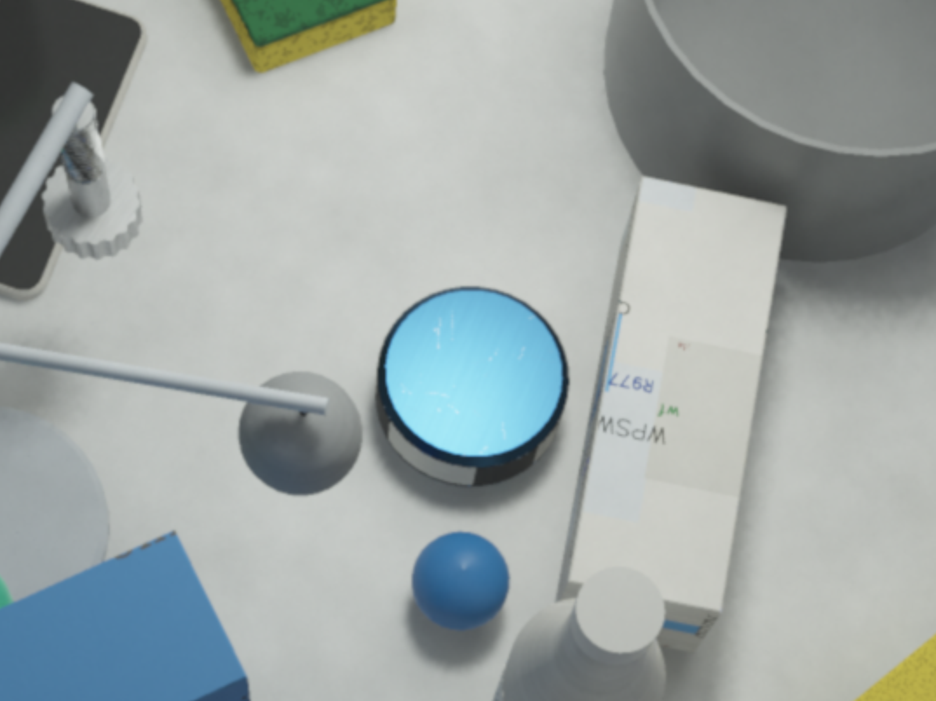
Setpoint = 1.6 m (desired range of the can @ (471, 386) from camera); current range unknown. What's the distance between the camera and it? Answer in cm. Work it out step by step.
Physical size ≈ 8.5 cm
Edges: (375, 386), (569, 386)
Size in pixels = 569 - 375 = 194 px
Focal length ≈ 2230 px
Depth = focal length × physical size / size in pixels = 2230 × 8.5 / 194 = 97.7 cm
